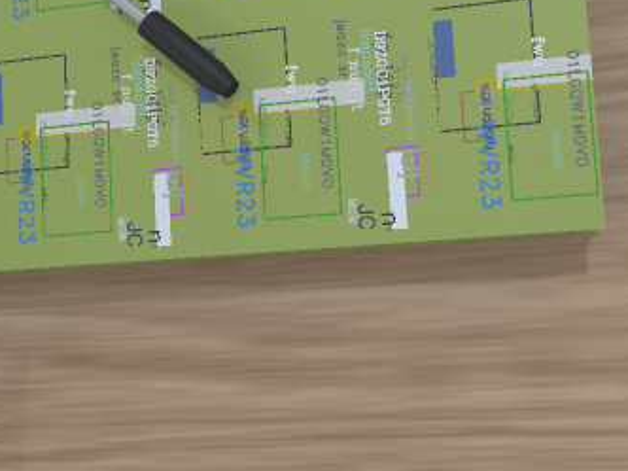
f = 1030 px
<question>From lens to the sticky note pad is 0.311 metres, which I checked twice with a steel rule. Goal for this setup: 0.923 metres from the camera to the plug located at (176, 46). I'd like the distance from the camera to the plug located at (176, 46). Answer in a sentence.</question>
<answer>The scene depth at the plug located at (176, 46) is 0.283 metres.</answer>
